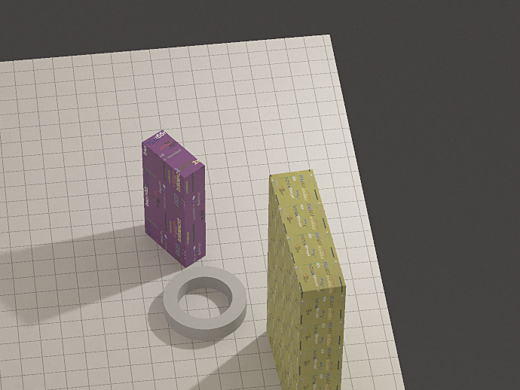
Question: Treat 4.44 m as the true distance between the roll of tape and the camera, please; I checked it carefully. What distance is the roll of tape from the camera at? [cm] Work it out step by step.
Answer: Depth = 444.0 cm, as given
There's nothing to calculate: the depth is 444.0 cm.
